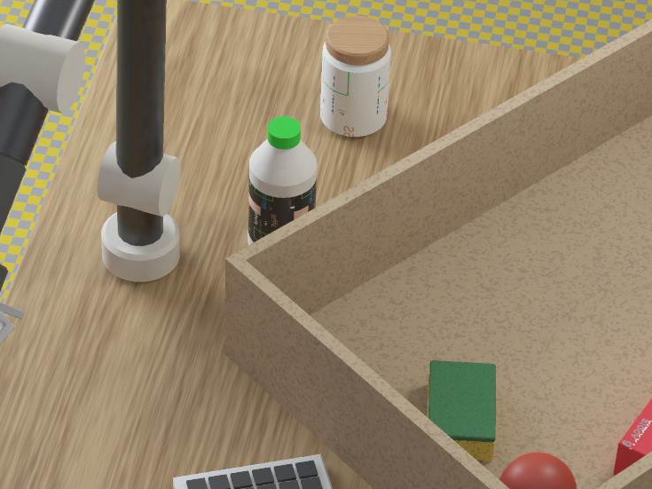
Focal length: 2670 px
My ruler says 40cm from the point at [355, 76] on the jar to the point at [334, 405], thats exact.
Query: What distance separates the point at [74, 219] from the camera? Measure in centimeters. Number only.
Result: 249
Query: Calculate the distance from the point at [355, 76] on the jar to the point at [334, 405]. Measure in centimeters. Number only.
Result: 40
